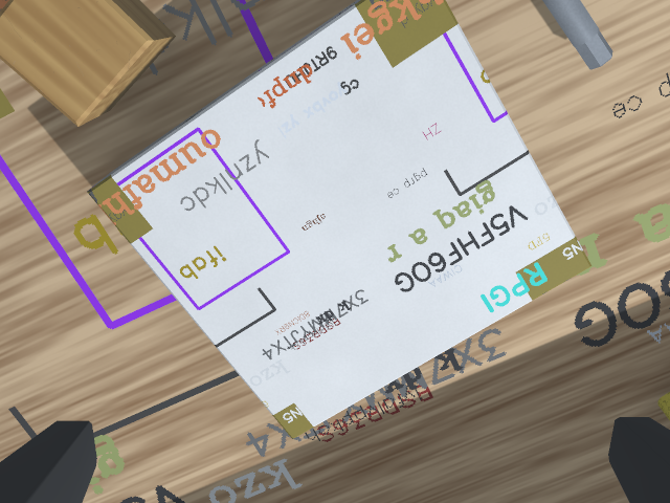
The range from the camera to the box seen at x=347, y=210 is 8.5 inches.
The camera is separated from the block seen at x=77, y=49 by 7.4 inches.
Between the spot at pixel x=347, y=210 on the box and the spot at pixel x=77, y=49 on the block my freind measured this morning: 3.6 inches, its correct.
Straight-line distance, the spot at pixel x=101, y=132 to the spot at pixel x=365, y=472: 6.9 inches.
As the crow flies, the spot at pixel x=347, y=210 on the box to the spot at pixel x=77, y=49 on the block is 3.6 inches.
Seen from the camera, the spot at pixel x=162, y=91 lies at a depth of 8.7 inches.
